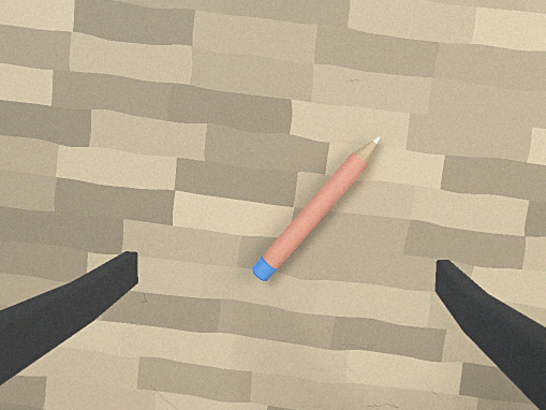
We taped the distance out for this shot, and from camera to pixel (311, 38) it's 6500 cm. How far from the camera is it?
6500 cm can't be right. It looks like about 22.8 cm.

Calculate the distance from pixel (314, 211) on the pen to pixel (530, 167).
10.8 cm

